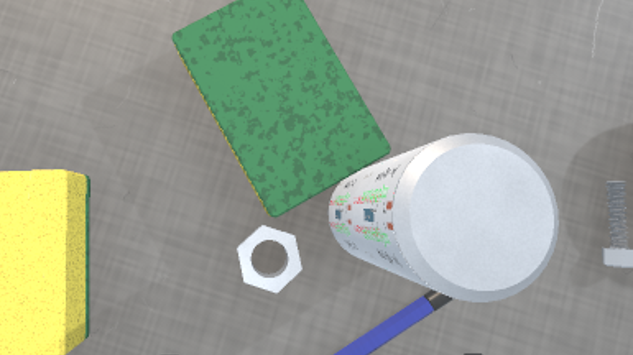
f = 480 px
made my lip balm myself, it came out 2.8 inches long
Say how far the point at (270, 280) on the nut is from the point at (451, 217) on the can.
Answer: 5.2 inches
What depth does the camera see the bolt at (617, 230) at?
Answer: 11.7 inches
